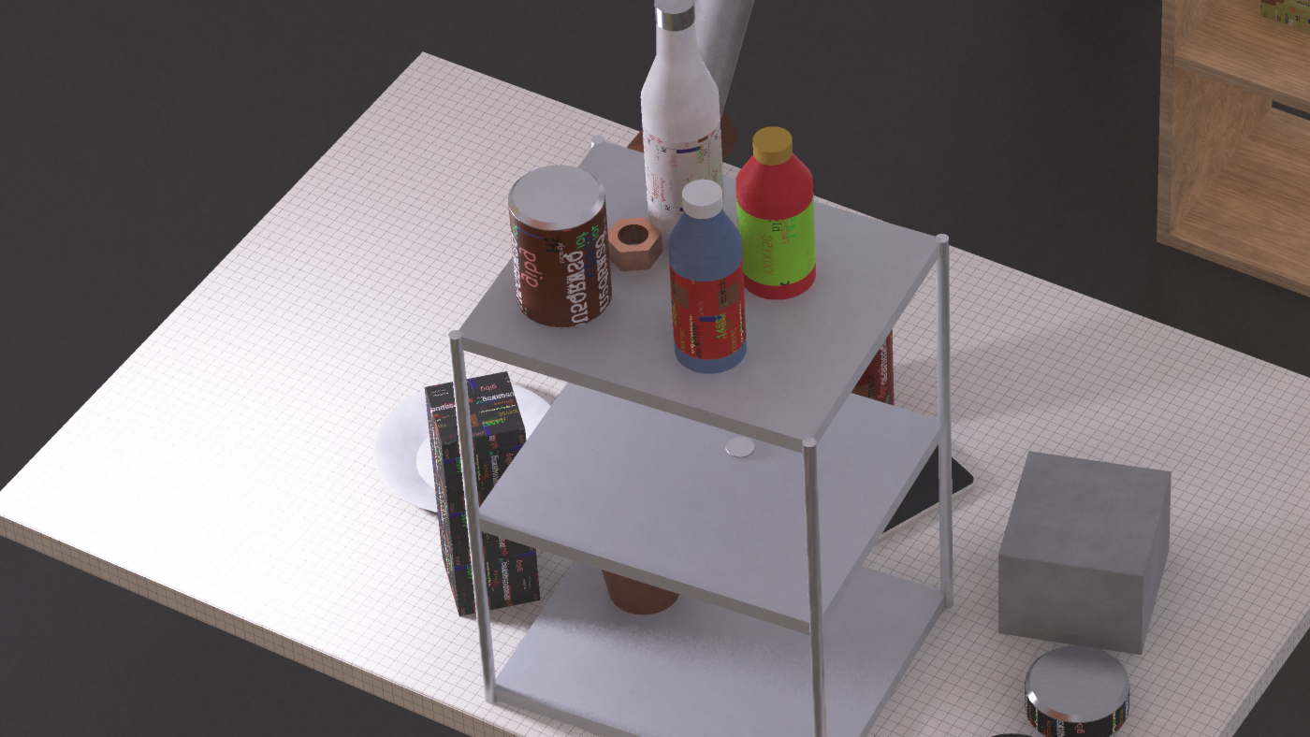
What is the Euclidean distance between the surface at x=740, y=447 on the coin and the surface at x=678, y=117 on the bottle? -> approx 0.34 meters
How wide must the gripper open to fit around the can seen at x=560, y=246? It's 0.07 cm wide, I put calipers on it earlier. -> 0.07 cm can't be right. It looks like about 0.07 meters.
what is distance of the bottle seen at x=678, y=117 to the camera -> Roughly 4.1 meters.
